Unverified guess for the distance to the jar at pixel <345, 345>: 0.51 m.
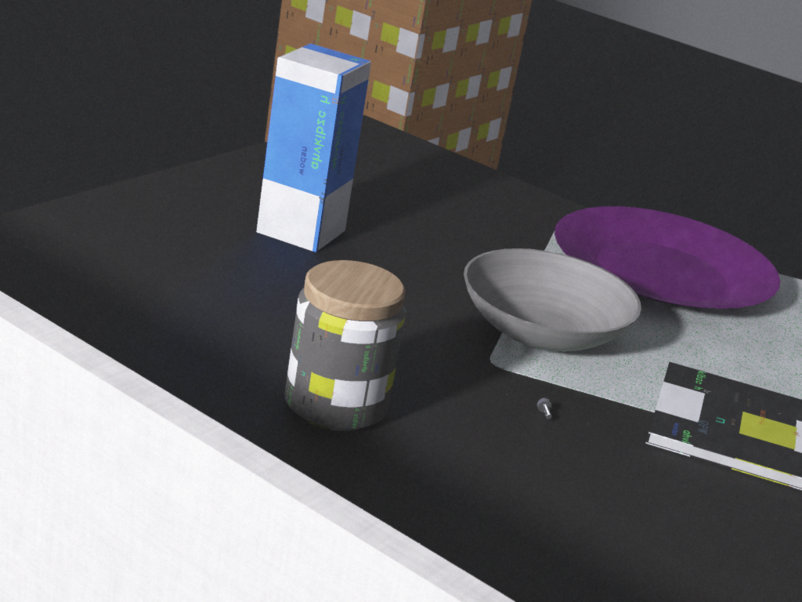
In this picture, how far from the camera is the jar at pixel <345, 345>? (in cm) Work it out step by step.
Real span ≈ 8.5 cm
Opposite edges: (292, 336), (397, 355)
Apparent span = √((397 - 292)² + (355 - 336)²) = 107 px
Focal length ≈ 1350 px
Distance from the camera = focal length × real span / apparent span = 1350 × 8.5 / 107 = 107.2 cm
